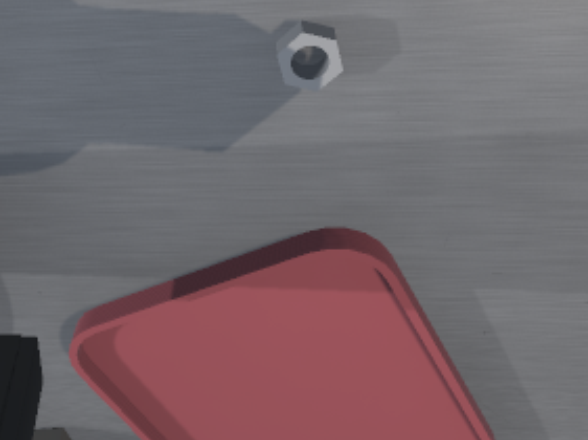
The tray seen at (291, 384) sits 28 centimetres from the camera.
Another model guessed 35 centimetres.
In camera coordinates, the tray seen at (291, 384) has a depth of 28 centimetres.
